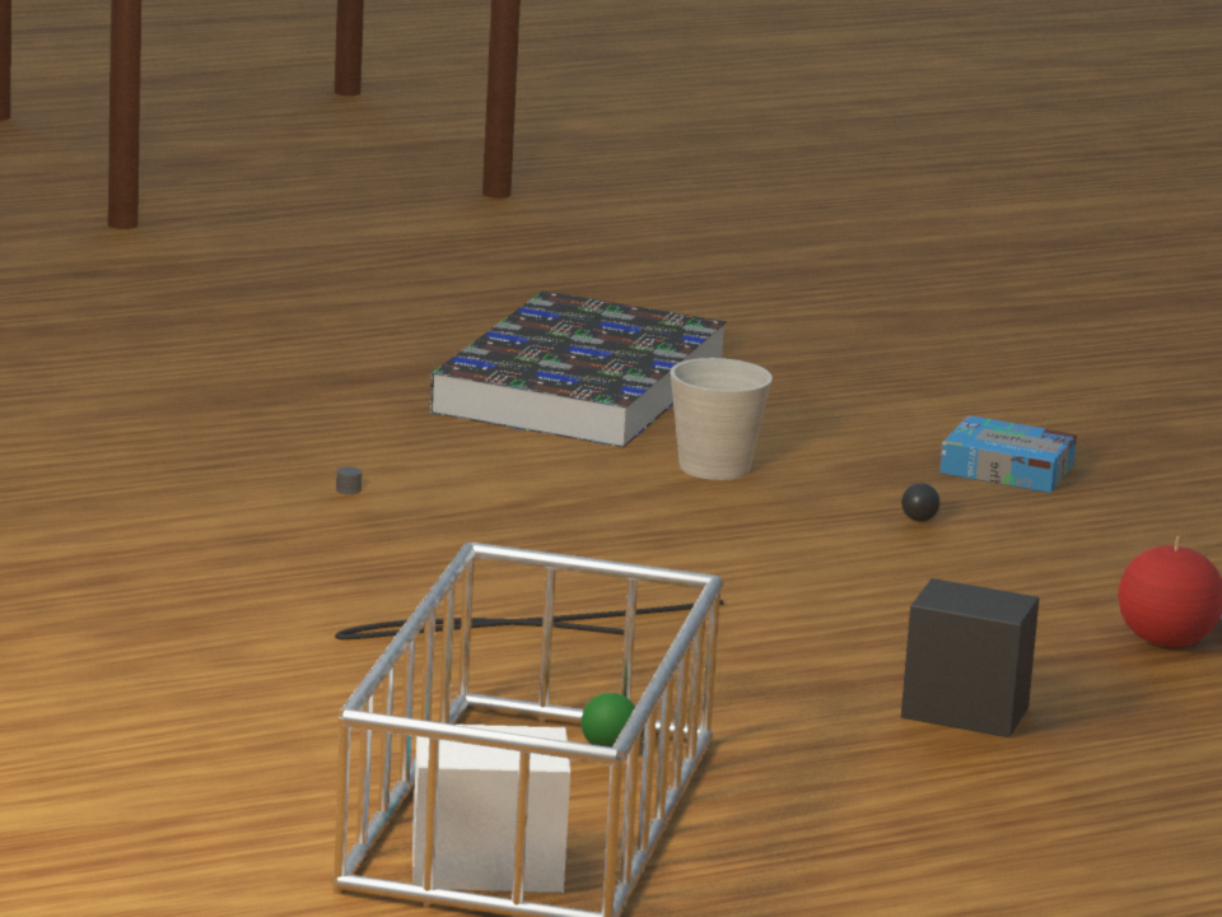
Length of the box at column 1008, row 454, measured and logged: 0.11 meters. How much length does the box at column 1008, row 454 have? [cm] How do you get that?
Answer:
Actual span ~ 11.0 cm (your figure)
There's nothing to calculate: the length is 11.0 cm.
